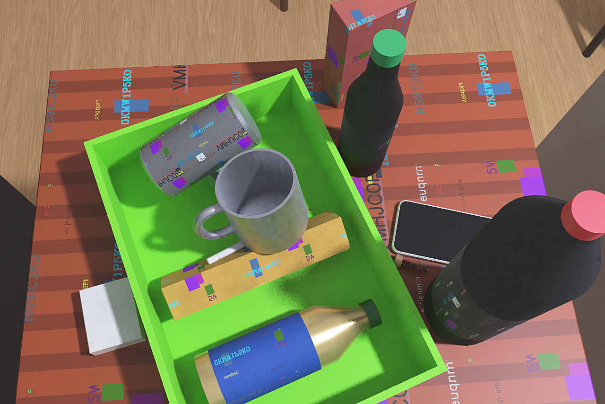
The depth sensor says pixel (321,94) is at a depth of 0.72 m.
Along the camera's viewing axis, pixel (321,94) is 0.72 m out.
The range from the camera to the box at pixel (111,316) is 0.592 m.
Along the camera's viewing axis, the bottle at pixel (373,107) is 0.545 m out.
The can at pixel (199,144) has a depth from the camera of 0.571 m.
